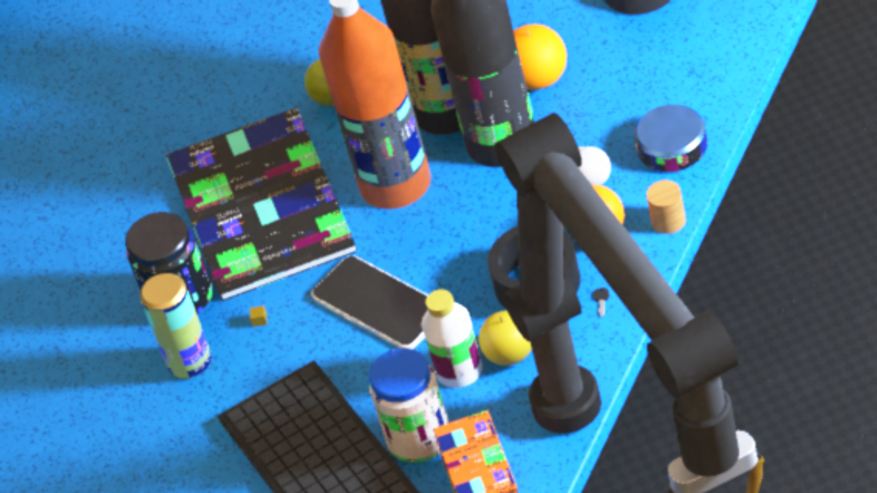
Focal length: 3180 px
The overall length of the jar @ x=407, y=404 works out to 0.13 meters.
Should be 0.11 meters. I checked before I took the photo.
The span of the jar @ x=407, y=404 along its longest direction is 0.11 meters.
